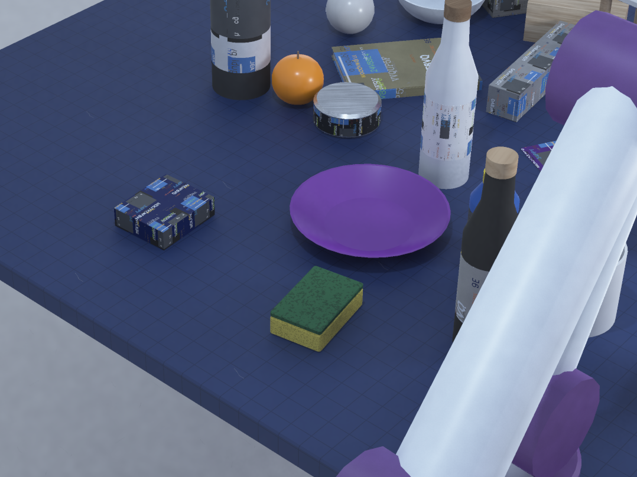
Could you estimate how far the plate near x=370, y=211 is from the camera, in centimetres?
171 centimetres.
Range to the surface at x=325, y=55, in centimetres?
201 centimetres.
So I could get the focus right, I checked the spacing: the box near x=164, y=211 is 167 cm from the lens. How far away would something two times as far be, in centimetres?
334 centimetres.
